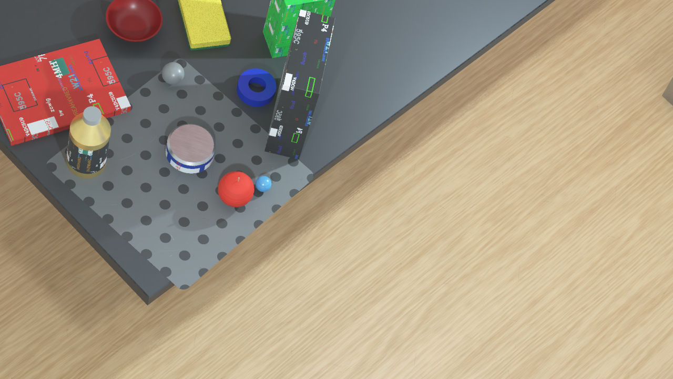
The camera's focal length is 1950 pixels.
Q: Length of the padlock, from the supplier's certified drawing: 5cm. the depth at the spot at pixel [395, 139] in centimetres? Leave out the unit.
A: 439
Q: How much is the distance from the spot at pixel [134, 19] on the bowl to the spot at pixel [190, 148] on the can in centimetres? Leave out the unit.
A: 30
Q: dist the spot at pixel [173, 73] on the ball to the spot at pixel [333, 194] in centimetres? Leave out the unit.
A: 92
